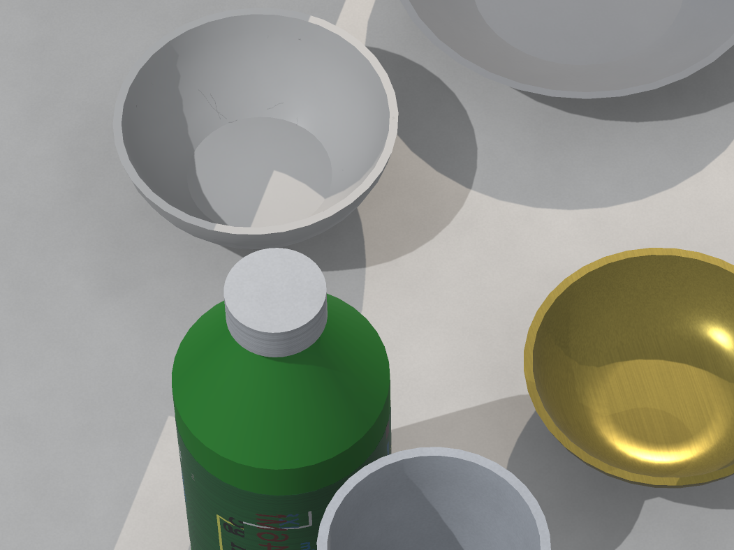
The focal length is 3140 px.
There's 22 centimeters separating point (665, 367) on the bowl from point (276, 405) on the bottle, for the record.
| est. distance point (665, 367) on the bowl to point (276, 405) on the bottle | 22 centimeters |
